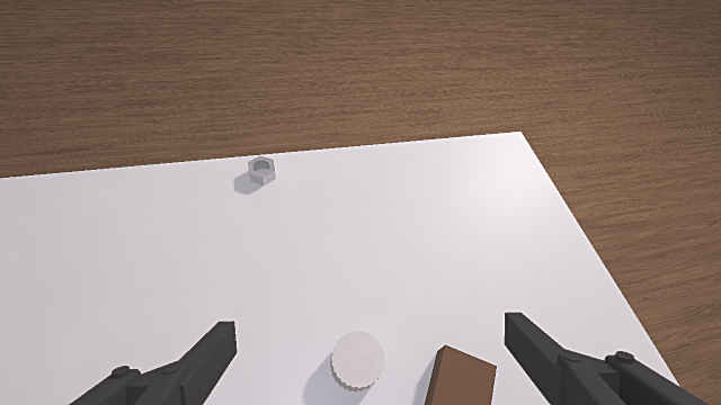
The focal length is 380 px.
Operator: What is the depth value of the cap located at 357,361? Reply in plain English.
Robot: 21.1 centimetres, roughly.
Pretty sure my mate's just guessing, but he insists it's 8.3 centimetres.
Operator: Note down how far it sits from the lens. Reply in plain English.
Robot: 21.1 centimetres, roughly.
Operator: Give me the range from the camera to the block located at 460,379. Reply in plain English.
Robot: 21.2 centimetres from the camera.
